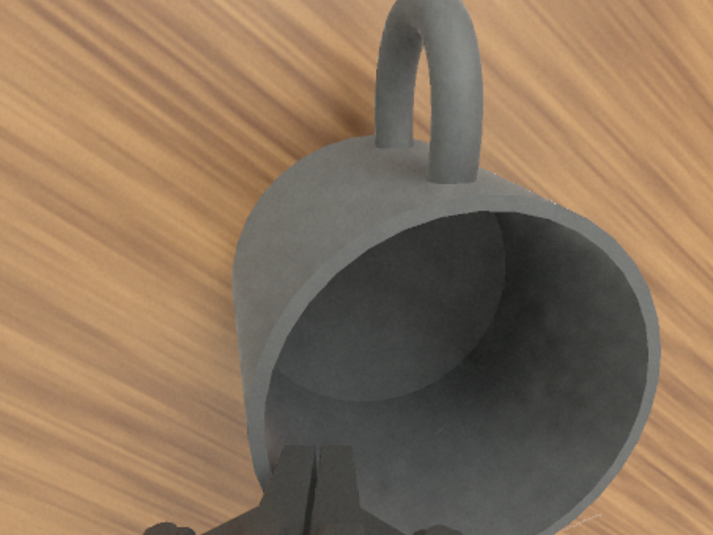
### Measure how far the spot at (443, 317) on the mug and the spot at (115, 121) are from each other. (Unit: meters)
About 0.109 m

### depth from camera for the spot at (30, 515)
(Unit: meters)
About 0.201 m

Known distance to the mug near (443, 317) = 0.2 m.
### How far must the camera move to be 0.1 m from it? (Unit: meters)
0.1 m

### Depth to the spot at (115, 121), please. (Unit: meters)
About 0.166 m

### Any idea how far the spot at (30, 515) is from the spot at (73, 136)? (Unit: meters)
About 0.115 m

